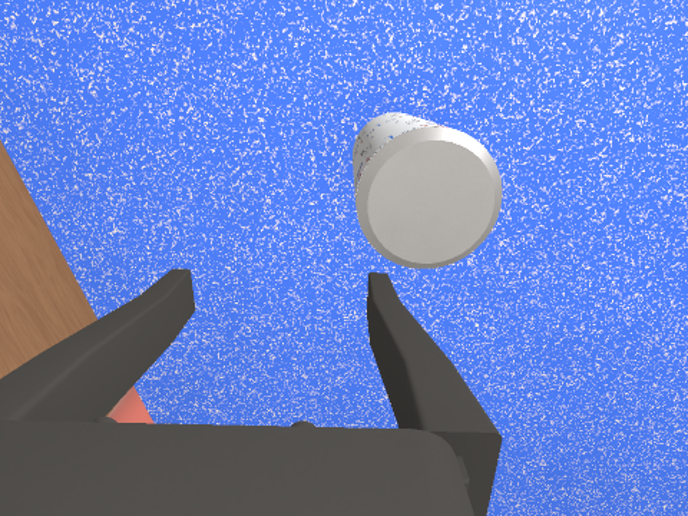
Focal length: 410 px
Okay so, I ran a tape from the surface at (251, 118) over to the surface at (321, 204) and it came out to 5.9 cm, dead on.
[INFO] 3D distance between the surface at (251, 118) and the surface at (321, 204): 5.9 cm
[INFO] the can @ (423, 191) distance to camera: 11.9 cm
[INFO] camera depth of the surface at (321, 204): 23.3 cm
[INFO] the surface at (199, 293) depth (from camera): 25.5 cm
